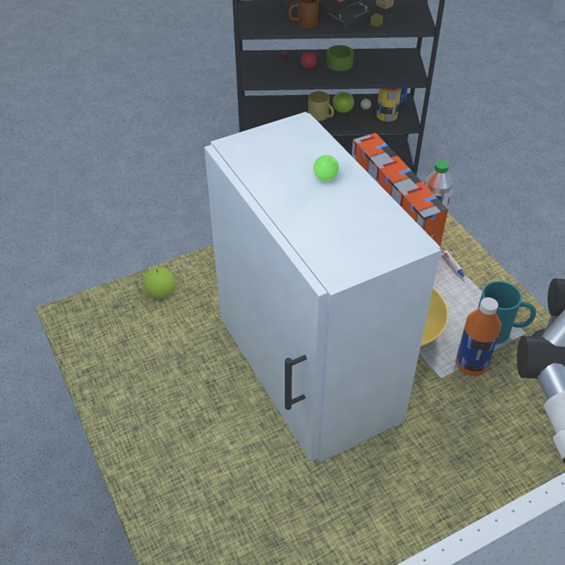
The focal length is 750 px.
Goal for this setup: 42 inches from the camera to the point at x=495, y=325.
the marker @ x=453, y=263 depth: 65 inches
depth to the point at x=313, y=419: 48 inches
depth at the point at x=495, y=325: 53 inches
